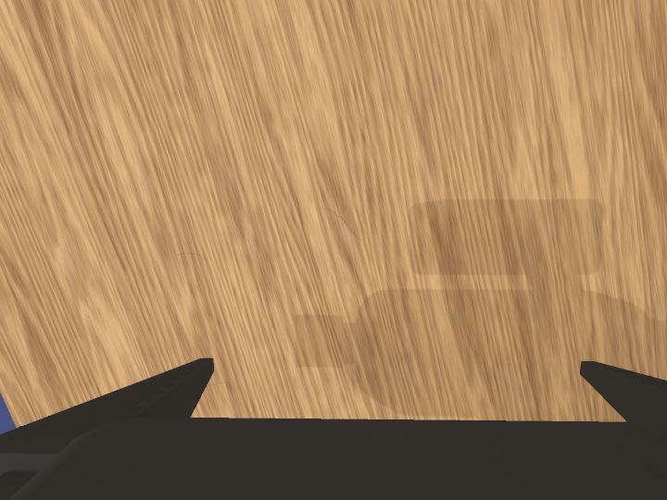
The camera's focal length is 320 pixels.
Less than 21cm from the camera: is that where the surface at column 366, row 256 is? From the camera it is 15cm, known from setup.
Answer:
Yep
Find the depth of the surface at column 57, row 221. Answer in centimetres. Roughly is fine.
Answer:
15cm
